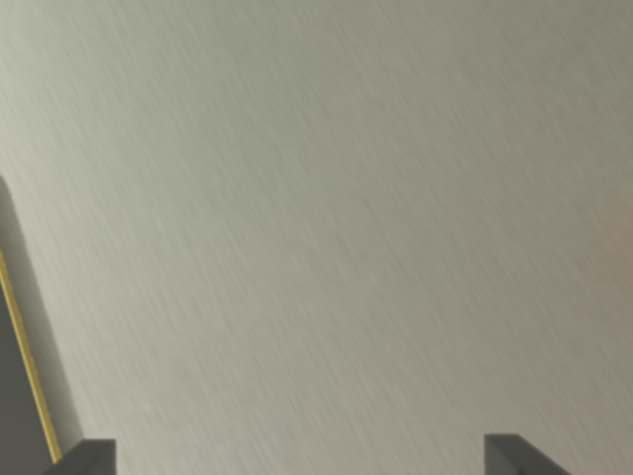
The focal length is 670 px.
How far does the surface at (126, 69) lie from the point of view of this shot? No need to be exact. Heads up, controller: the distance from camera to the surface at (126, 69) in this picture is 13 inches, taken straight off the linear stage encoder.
13 inches.
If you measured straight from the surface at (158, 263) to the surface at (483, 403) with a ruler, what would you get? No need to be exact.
7 inches.
